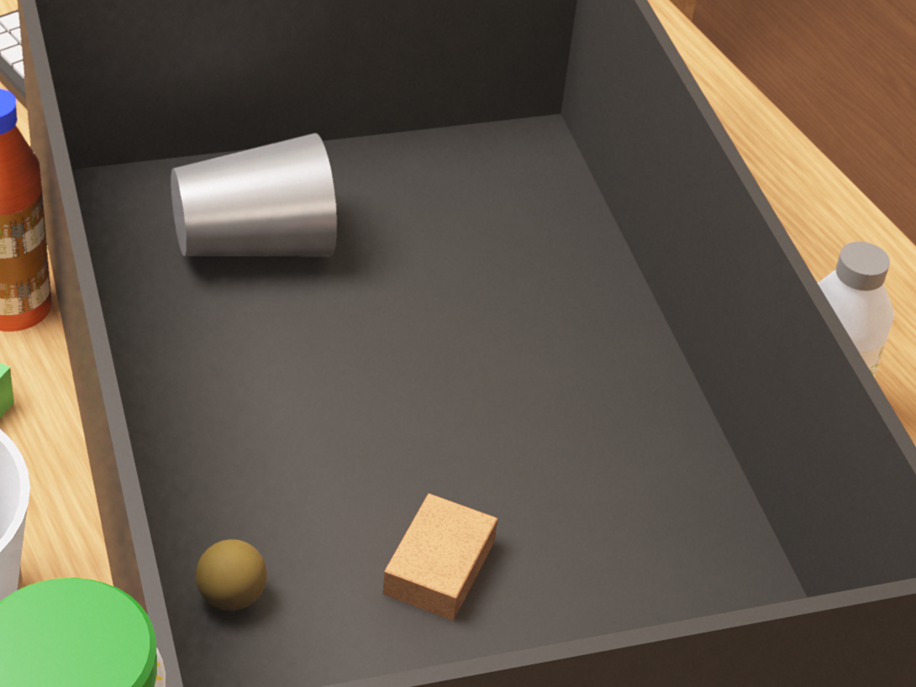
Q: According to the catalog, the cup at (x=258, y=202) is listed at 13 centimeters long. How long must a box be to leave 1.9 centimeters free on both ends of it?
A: 16.8 centimeters
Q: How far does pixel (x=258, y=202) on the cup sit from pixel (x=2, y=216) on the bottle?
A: 20.3 centimeters
